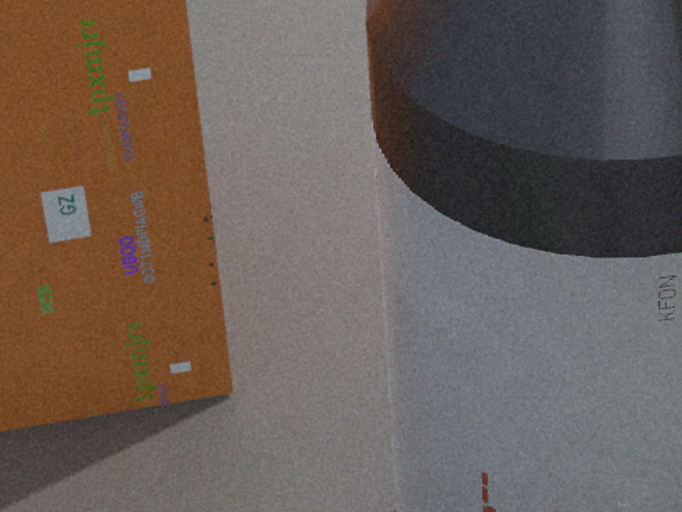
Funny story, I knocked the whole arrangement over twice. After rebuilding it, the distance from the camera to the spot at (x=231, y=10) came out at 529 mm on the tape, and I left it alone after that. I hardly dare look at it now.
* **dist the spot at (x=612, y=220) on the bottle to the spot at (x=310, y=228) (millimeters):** 165
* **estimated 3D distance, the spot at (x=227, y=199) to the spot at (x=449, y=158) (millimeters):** 167
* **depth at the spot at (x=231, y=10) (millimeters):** 529
